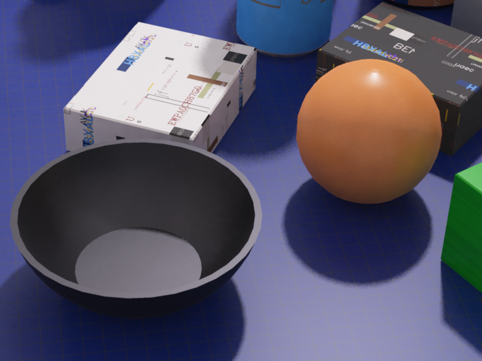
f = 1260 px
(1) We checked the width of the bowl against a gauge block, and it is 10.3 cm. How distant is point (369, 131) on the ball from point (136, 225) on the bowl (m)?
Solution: Straight-line distance, point (136, 225) on the bowl to point (369, 131) on the ball: 0.113m.
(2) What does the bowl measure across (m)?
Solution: The width of the bowl is 0.103m.
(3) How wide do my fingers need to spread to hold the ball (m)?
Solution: The ball measures 0.065m across.
